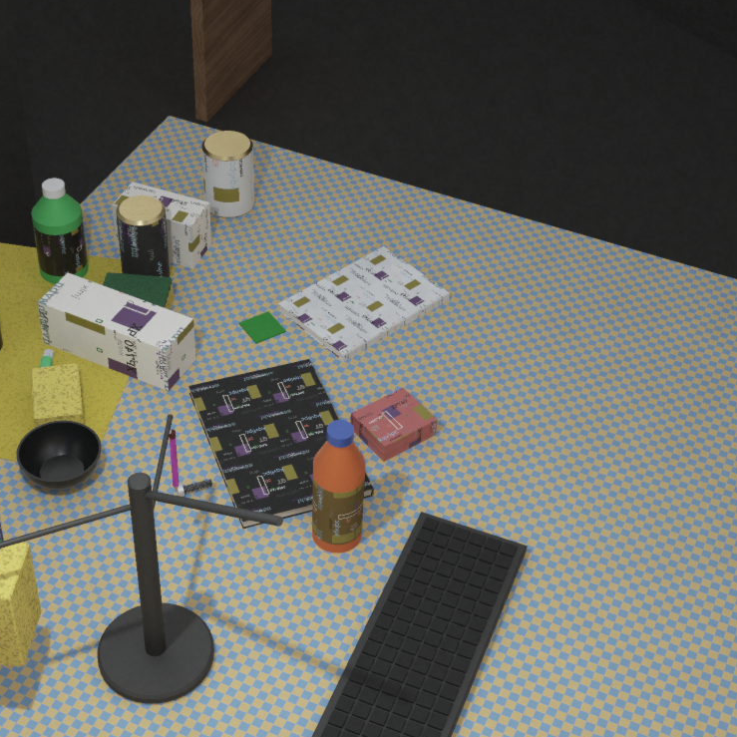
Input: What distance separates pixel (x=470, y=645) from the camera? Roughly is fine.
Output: 1.6 m
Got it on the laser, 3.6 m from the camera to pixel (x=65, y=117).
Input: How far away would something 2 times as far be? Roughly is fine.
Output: 7.2 m
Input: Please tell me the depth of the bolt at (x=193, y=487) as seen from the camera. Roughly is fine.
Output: 1.7 m
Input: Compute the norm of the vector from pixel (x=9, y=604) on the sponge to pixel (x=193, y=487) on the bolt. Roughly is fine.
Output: 0.4 m
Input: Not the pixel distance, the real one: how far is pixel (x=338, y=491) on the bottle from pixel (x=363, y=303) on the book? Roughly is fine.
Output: 0.4 m
